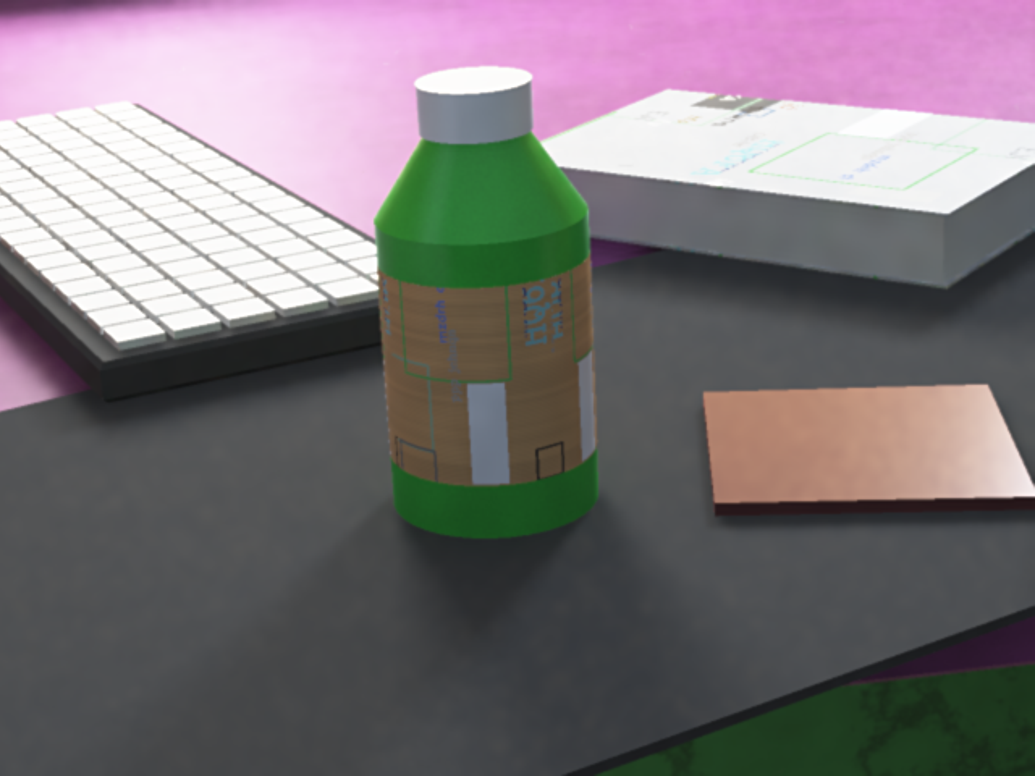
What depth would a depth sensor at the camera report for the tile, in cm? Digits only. 60
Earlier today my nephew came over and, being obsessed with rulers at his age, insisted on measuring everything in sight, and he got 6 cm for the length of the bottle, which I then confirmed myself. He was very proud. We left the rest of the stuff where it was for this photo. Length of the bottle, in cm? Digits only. 6
